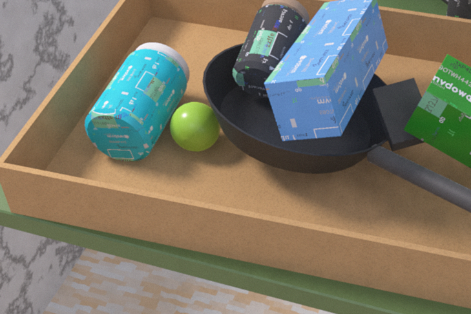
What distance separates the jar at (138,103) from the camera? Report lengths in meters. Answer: about 0.994 metres
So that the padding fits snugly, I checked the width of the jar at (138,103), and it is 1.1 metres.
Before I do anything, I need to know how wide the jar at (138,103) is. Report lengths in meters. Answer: About 0.08 metres, going by the photo. Is 1.1 metres a typo?
